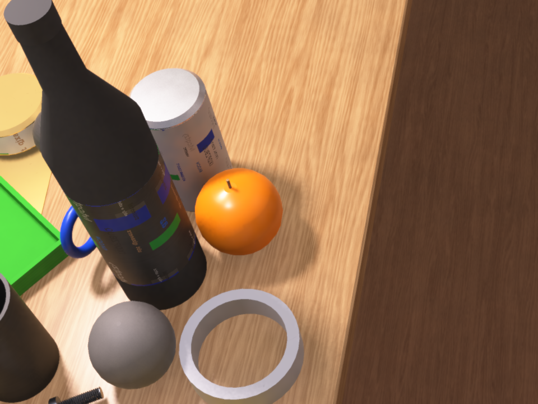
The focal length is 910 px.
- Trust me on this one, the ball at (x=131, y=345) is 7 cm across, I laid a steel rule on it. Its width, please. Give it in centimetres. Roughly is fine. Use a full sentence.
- In reality, the ball at (x=131, y=345) is 7 cm wide.
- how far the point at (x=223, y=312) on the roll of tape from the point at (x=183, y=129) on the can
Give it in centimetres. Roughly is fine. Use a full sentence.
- A string stretched from the point at (x=223, y=312) on the roll of tape to the point at (x=183, y=129) on the can would measure 16 cm.
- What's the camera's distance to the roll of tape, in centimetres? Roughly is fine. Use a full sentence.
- The z-distance from the camera to the roll of tape is 77 cm.
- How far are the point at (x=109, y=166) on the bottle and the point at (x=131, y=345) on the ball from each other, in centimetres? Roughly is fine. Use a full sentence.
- The distance from the point at (x=109, y=166) on the bottle to the point at (x=131, y=345) on the ball is 15 cm.
